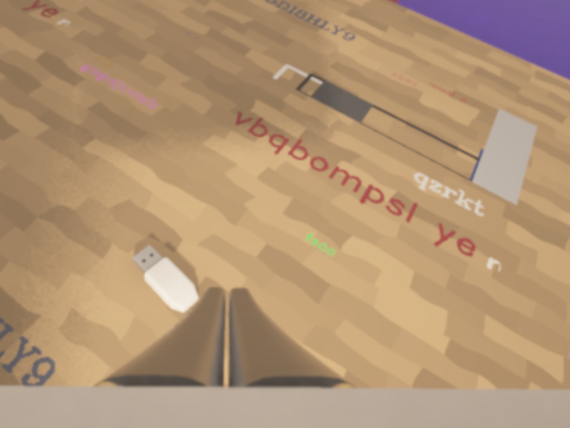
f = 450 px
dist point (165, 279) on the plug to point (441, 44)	0.354m
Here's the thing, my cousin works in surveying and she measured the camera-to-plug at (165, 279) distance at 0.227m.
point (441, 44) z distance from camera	0.434m
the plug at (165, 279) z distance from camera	0.227m
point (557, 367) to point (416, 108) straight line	0.2m
